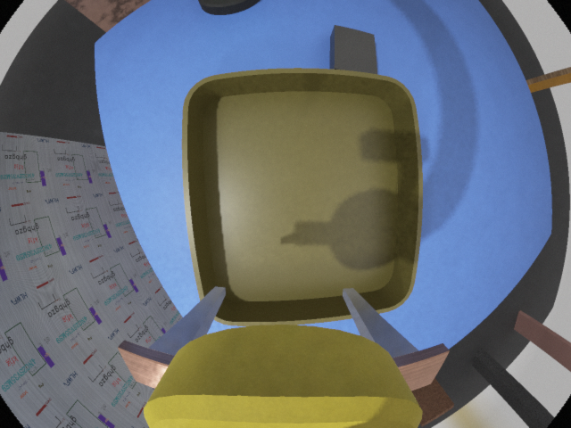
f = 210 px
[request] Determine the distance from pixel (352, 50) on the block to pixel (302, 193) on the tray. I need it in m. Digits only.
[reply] 0.168
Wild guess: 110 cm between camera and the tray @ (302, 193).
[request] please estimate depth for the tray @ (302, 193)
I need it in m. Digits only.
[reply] 0.21
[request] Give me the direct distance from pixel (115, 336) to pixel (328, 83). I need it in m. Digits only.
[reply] 0.621
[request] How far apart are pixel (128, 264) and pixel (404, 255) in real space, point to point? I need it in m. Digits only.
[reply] 0.655
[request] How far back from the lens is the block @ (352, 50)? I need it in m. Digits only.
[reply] 0.168
